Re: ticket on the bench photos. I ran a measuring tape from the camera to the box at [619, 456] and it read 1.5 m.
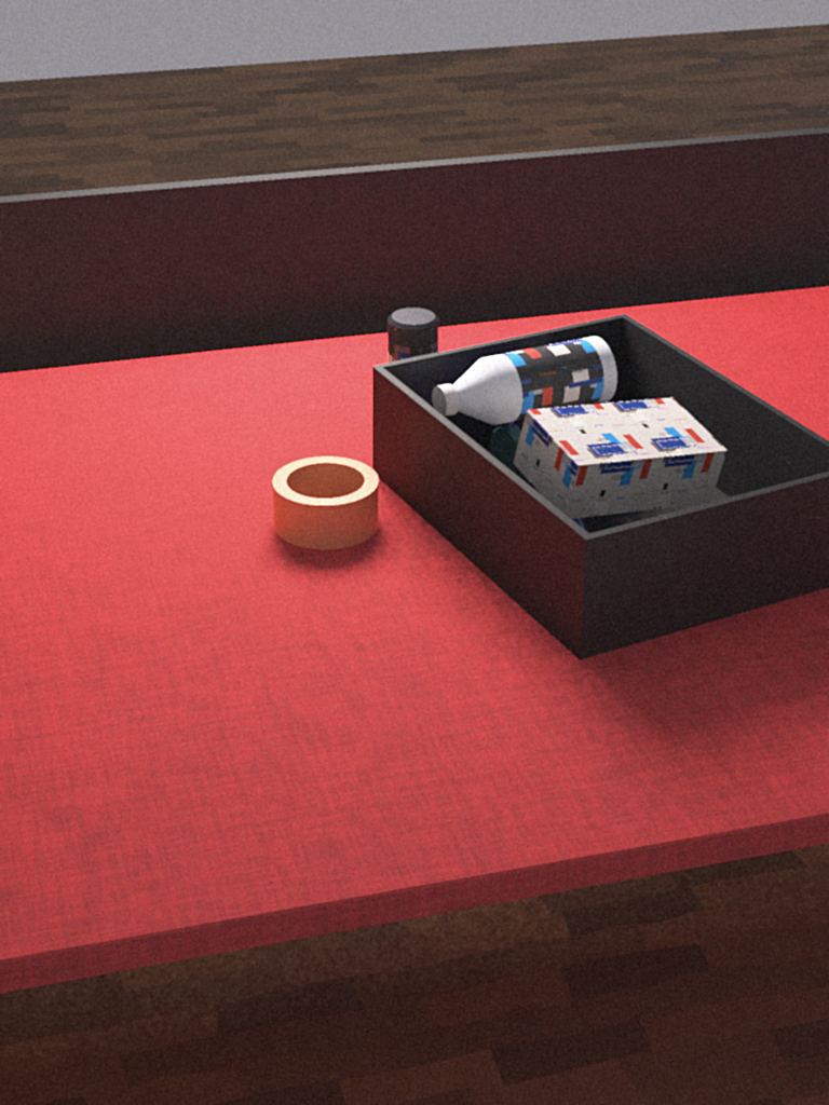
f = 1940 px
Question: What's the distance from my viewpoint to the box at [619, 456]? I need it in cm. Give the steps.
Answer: Distance ≈ 150.0 cm, as given
So the depth is 150.0 cm.
